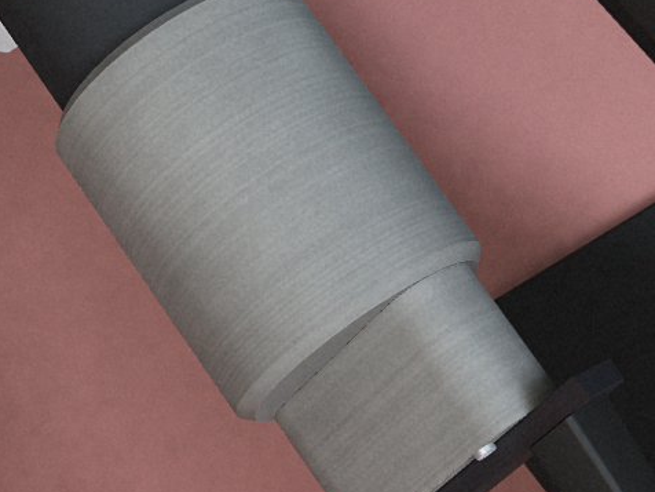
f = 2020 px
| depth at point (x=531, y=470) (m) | 0.642 |
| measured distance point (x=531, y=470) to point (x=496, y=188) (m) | 0.11 |
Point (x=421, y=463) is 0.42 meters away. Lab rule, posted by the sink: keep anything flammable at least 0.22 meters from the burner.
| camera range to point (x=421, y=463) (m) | 0.42 |
